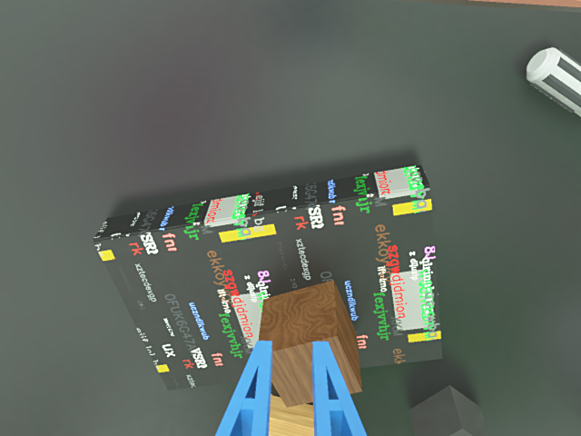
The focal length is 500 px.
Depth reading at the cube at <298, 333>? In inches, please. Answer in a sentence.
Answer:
The z-distance from the camera to the cube at <298, 333> is 10.6 inches.
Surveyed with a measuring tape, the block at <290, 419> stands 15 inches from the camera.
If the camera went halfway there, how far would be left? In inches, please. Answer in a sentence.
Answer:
It works out to 7.5 inches.
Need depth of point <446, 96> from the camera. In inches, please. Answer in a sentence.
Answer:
The distance from the camera to point <446, 96> is 10.4 inches.
